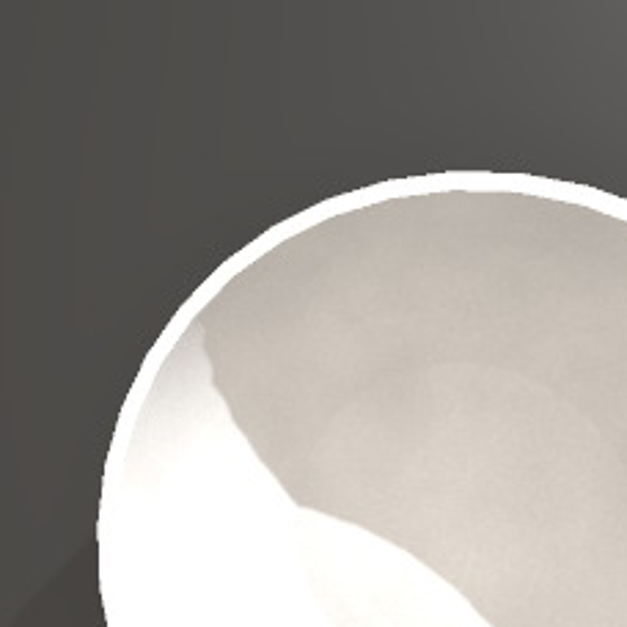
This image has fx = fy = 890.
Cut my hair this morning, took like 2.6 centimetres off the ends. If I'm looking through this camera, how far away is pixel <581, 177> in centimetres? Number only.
18.2
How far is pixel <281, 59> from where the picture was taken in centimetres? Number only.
19.6
